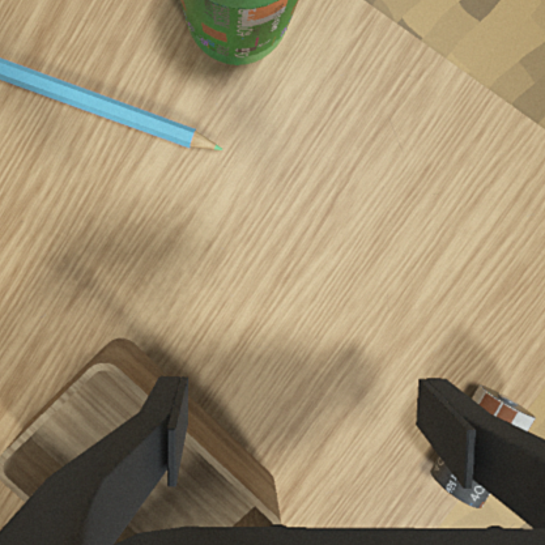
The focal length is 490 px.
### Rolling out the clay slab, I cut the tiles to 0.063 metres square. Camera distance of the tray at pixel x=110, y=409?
Looks like 0.242 metres.

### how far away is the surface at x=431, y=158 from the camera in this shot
0.236 metres, roughly.

